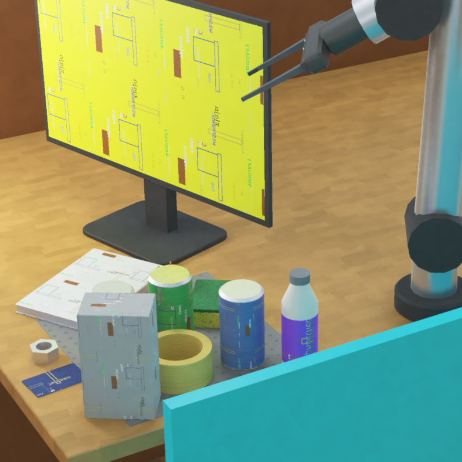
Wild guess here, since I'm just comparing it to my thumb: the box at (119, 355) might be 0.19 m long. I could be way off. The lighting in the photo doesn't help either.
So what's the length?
About 0.18 m
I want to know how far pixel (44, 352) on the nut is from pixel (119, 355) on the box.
About 0.22 m
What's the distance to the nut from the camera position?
About 2.08 m
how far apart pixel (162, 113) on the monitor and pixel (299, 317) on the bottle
About 0.51 m
